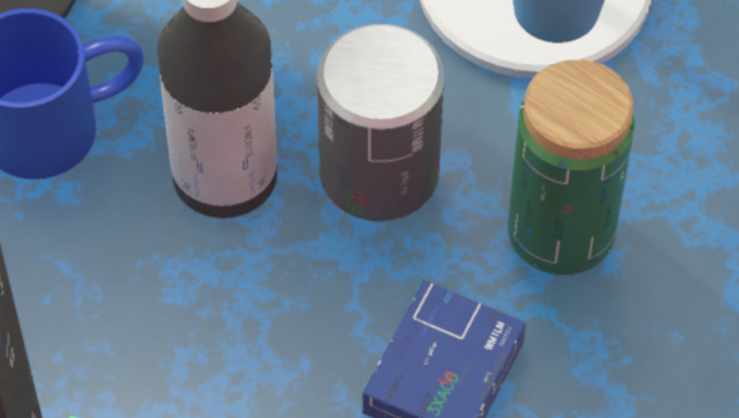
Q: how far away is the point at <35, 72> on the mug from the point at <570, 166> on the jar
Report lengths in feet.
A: 1.2
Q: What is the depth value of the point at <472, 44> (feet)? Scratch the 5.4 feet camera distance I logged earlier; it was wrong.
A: 5
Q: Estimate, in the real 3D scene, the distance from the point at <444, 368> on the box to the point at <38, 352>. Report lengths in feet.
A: 0.8
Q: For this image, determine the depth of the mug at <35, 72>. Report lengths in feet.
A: 4.9
